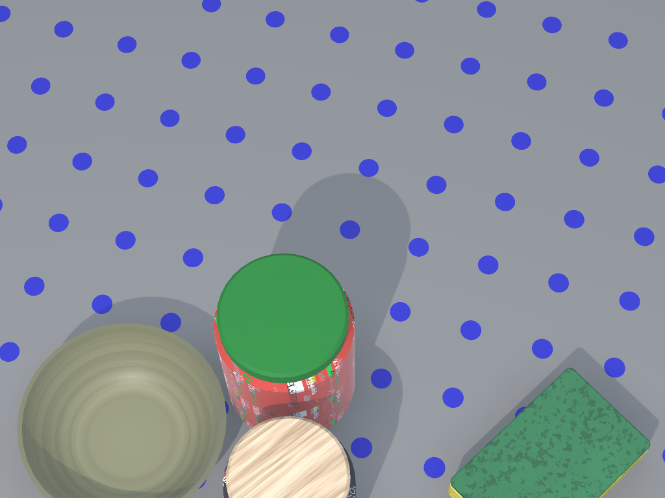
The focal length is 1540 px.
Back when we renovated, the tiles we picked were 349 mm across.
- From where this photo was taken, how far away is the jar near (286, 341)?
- 901 mm
